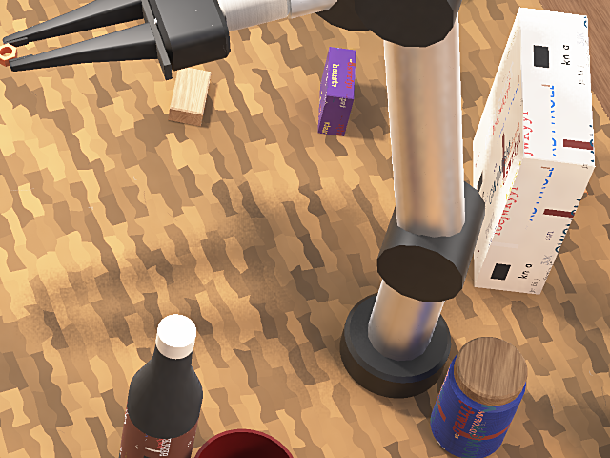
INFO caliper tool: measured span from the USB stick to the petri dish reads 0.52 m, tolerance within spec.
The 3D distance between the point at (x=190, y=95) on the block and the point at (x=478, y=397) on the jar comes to 0.45 m.
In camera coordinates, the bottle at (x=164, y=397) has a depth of 1.65 m.
